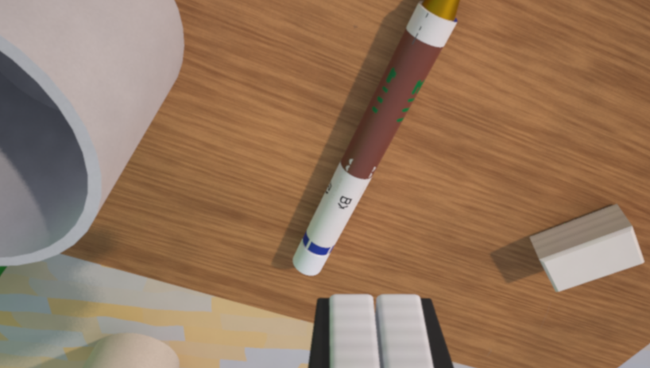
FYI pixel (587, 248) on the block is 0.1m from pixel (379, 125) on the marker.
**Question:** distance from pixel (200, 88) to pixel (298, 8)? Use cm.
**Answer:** 4.5 cm

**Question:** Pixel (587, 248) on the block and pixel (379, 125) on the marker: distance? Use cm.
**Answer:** 10 cm

